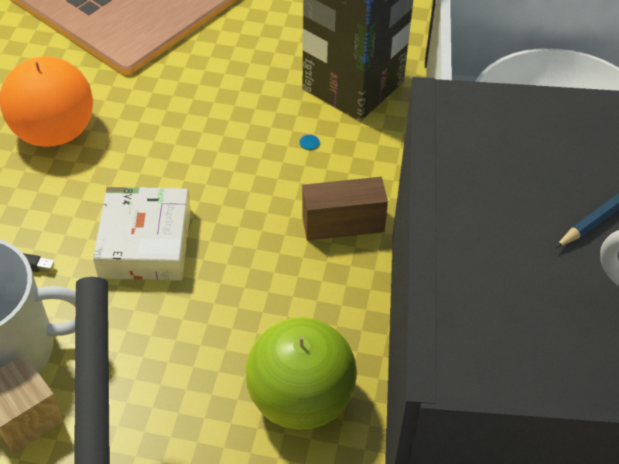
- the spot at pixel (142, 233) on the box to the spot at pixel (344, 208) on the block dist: 17.1 cm
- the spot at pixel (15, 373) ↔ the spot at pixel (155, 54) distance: 39.8 cm
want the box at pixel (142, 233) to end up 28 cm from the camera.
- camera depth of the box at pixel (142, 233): 84.6 cm
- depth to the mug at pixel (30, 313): 74.9 cm
